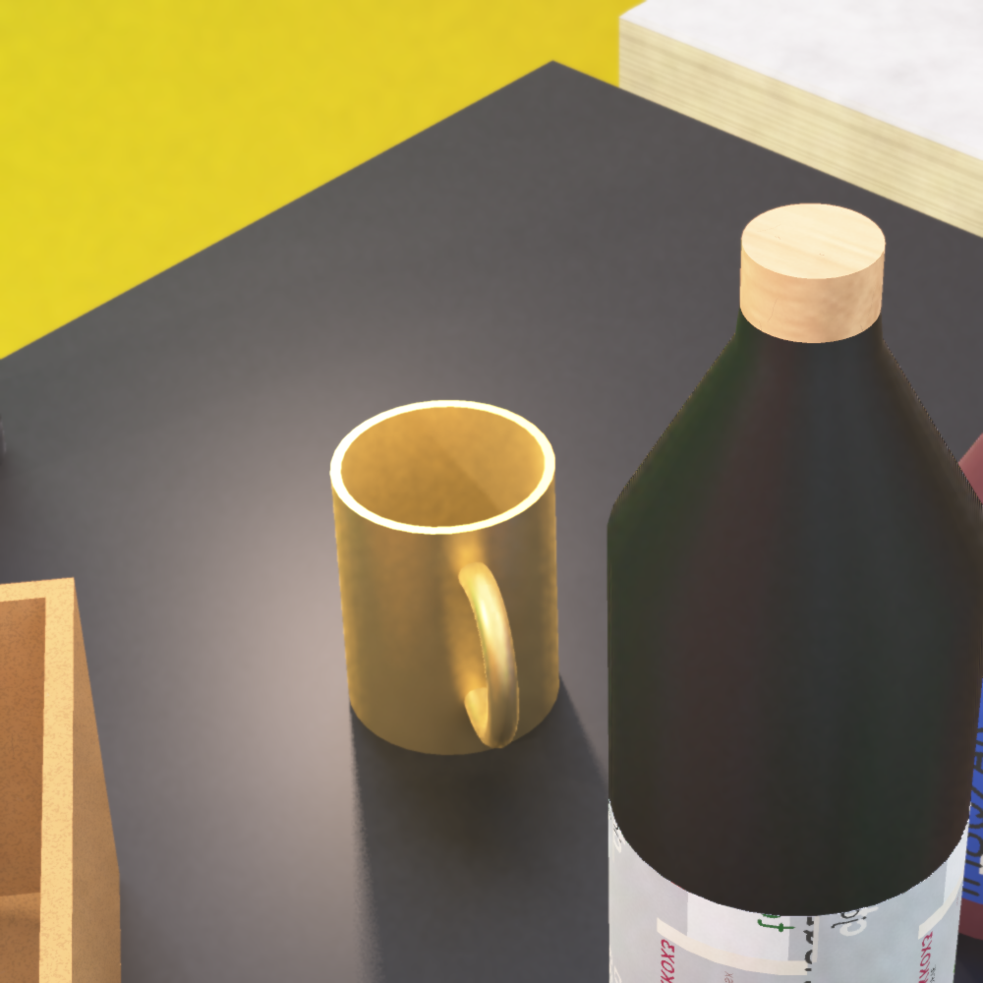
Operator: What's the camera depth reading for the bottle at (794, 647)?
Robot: About 0.596m.
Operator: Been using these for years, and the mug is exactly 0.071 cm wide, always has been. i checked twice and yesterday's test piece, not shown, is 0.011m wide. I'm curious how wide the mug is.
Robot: 0.071 cm can't be right. It looks like about 0.071m.
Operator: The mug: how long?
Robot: About 0.117m.
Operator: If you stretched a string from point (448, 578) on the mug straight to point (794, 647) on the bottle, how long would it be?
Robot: About 0.291m.
